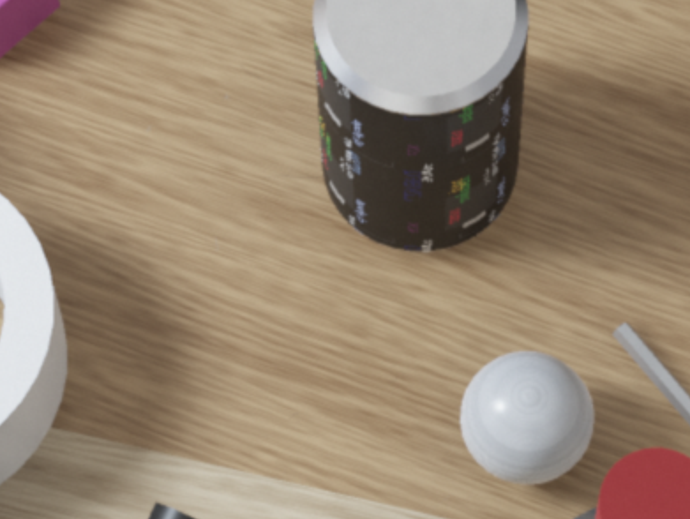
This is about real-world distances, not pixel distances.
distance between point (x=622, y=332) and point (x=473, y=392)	6.4 cm
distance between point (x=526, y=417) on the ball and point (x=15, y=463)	16.8 cm
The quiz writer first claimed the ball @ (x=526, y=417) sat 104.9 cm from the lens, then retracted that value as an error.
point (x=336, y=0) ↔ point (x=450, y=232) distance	11.5 cm
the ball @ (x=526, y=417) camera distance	109.2 cm
